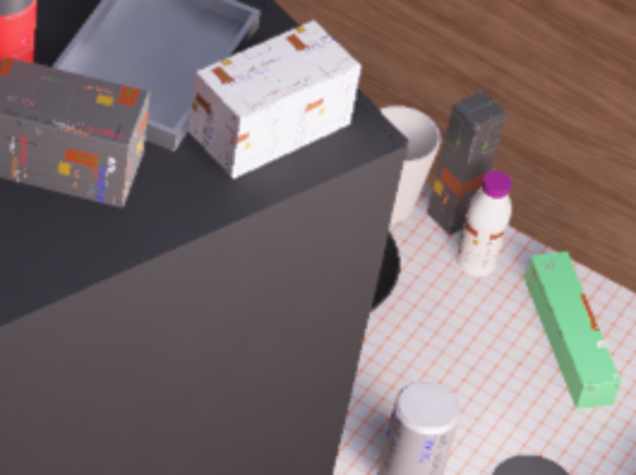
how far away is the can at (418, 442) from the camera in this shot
2.33 meters.
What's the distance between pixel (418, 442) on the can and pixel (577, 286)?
0.34 meters.
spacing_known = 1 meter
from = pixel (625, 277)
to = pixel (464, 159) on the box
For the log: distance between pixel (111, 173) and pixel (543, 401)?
0.74 meters.
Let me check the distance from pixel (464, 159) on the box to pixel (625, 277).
1 meter.
